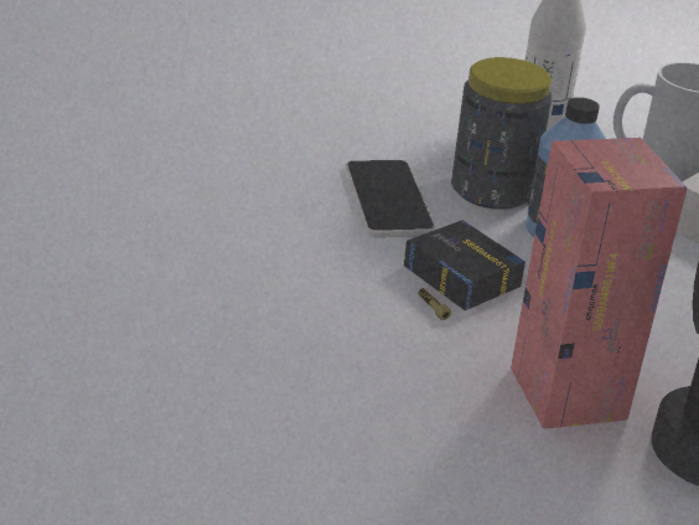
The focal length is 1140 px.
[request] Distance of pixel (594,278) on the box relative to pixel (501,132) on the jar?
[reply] 33 cm
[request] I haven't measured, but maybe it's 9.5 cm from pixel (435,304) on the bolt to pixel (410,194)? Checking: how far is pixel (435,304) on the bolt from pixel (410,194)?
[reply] 19.4 cm
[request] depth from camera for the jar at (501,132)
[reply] 111.1 cm
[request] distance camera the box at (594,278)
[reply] 81.3 cm
